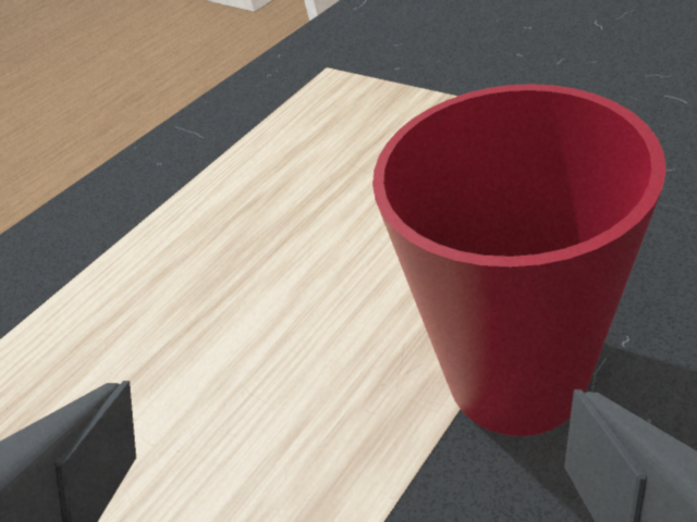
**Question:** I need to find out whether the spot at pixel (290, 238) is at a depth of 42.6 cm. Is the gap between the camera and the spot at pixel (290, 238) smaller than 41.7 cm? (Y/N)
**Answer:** Y

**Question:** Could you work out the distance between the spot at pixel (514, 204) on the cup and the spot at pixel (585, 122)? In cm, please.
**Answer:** around 3.9 cm

